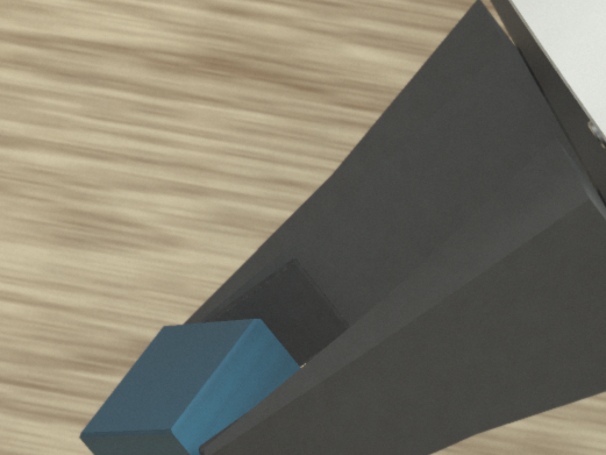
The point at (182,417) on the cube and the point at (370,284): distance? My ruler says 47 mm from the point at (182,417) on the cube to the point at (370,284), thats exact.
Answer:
You said it's 47 mm.
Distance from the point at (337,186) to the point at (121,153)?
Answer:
245 mm
